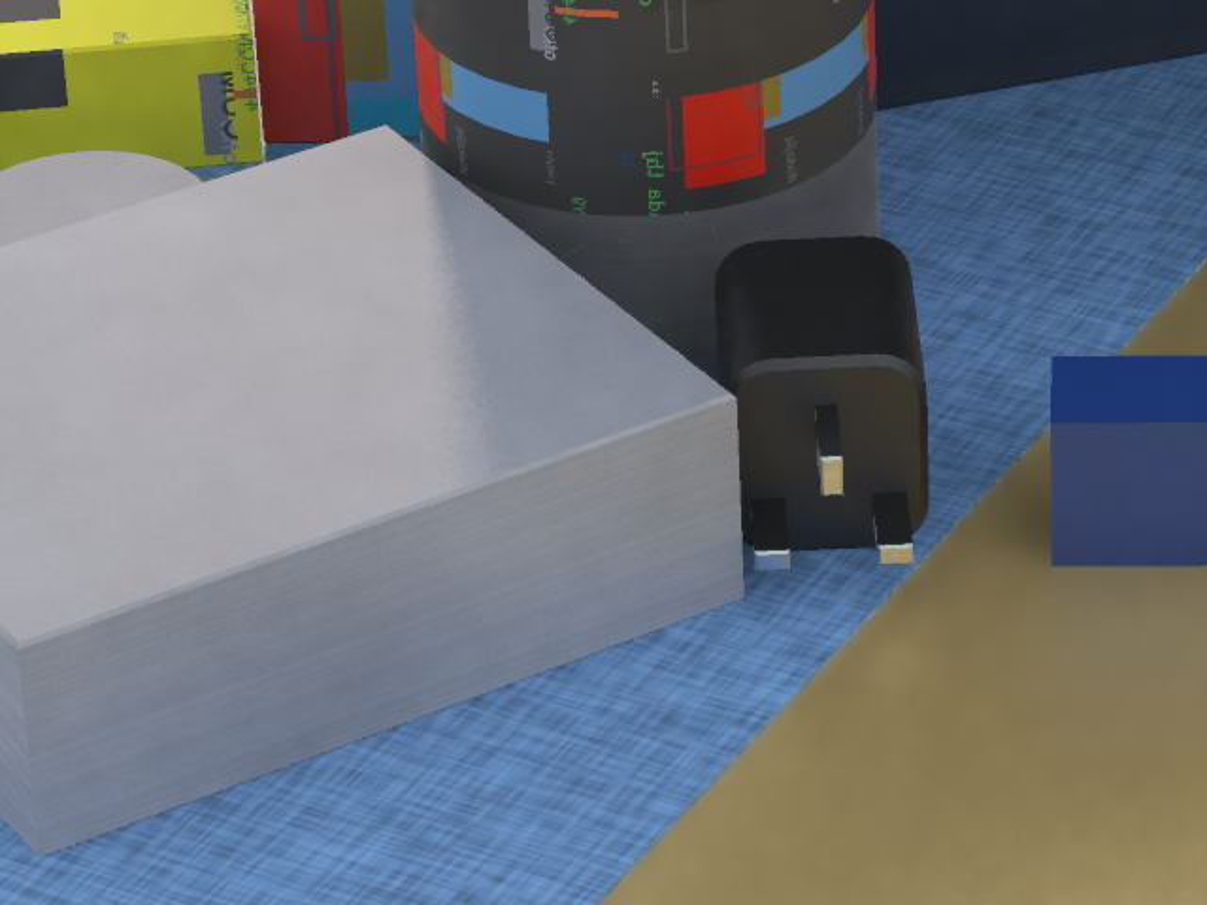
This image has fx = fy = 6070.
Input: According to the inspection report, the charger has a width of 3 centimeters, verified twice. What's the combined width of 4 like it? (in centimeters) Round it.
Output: 12 centimeters
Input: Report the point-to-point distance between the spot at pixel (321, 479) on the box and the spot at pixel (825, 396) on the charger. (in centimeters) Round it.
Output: 9 centimeters
